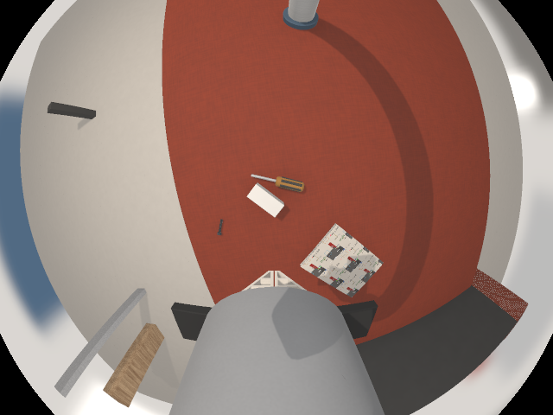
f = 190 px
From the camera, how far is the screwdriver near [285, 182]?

Roughly 38.3 cm.

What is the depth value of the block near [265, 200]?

Roughly 37.5 cm.

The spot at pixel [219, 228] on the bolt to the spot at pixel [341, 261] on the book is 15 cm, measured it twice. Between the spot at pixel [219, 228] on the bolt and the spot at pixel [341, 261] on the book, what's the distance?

15 cm.

